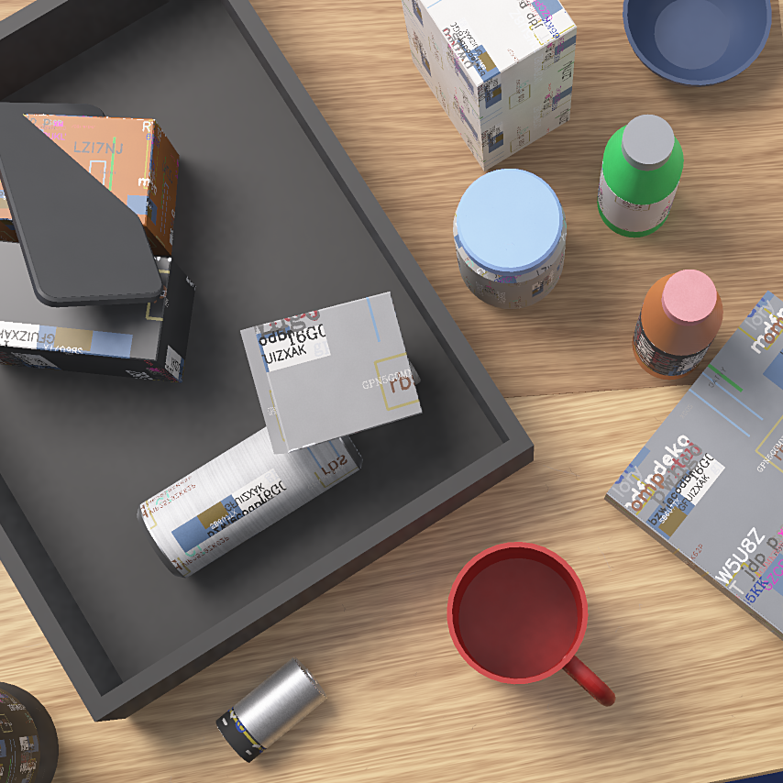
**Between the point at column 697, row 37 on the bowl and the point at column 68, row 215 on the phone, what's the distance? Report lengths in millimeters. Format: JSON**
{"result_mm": 423}

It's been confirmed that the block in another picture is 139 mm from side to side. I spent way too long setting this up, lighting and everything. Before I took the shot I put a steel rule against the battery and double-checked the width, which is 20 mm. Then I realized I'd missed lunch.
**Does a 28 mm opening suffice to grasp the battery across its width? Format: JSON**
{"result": true}

